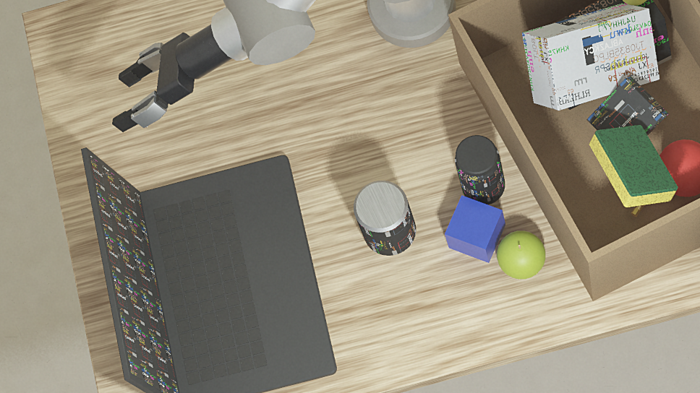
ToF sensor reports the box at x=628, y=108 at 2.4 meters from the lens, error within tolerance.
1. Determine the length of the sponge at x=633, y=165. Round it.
~0.1 meters.
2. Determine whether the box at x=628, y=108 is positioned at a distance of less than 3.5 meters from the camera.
Yes.
